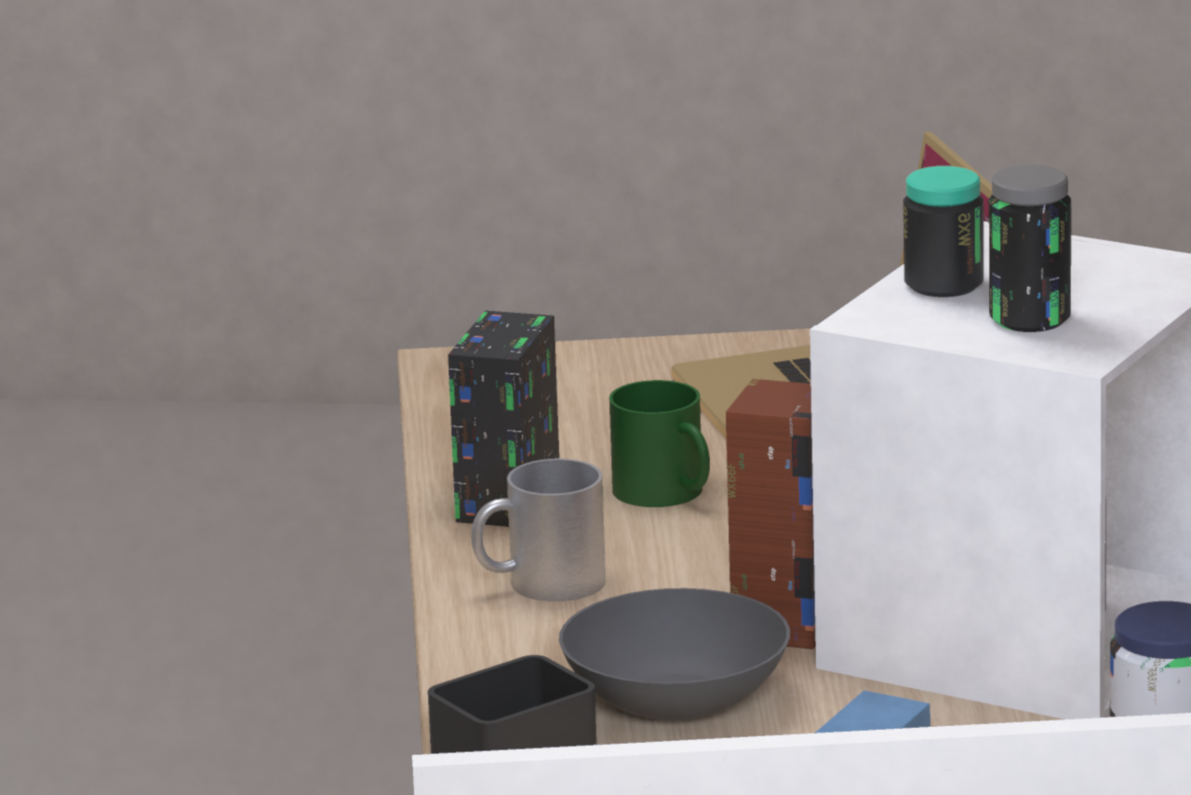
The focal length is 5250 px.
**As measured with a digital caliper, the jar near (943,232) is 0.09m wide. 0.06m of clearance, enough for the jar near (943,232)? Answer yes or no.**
No.

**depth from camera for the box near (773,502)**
6.08m.

